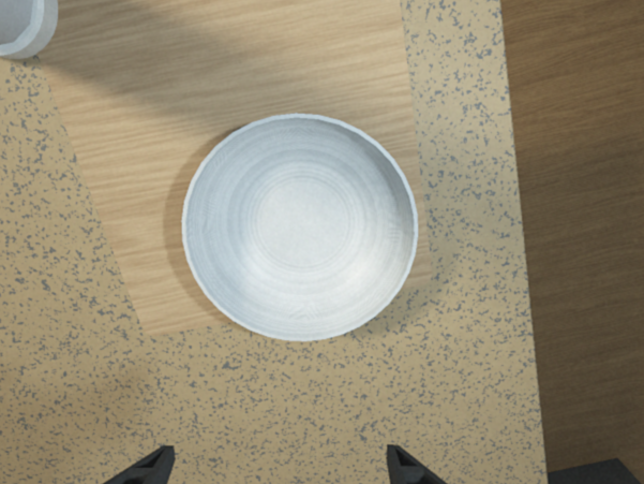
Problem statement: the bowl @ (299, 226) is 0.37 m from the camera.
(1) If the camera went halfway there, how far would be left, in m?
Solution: 0.185
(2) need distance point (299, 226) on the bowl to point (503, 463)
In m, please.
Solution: 0.39
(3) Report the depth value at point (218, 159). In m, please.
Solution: 0.316
